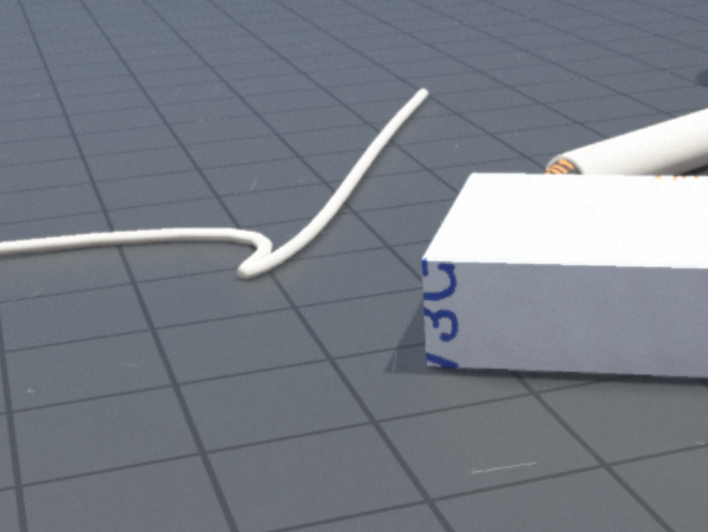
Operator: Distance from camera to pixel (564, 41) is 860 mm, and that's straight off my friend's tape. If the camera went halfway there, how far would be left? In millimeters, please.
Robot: 430 mm
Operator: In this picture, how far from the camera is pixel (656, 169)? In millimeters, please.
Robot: 549 mm
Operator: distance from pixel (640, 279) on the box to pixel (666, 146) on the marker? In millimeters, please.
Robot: 188 mm
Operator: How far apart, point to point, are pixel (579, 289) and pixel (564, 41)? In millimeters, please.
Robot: 503 mm
